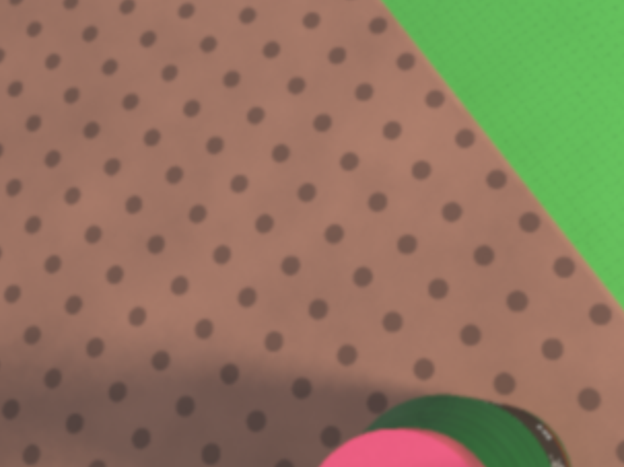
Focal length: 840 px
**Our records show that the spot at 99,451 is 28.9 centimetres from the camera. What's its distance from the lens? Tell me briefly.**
In camera coordinates, the spot at 99,451 has a depth of 28.9 centimetres.

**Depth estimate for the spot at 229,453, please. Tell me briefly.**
The range from the camera to the spot at 229,453 is 27.4 centimetres.

